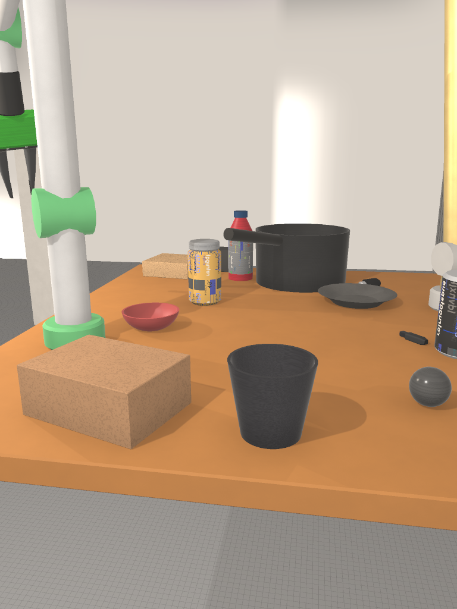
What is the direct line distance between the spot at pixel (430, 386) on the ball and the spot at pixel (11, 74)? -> 83.2 centimeters
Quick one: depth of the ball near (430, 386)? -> 52.1 centimeters
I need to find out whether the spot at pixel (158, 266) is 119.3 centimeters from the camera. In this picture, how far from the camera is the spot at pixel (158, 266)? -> 114.2 centimeters
